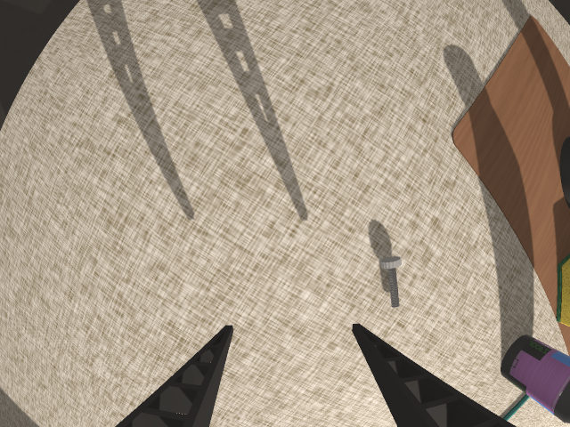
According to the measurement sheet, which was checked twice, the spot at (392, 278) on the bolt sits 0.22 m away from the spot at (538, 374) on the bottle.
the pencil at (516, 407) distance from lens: 0.229 m
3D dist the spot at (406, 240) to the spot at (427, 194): 0.045 m
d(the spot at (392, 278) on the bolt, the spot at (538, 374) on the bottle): 0.22 m
